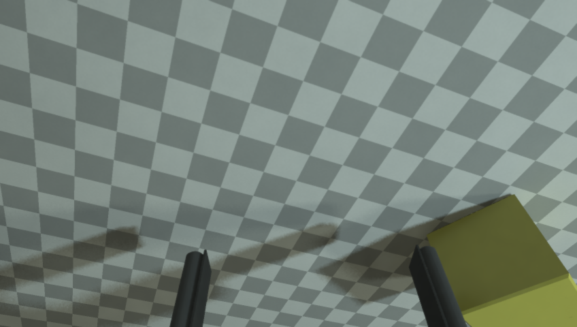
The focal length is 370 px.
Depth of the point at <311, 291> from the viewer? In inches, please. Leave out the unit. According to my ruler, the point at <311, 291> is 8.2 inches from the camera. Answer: 8.2
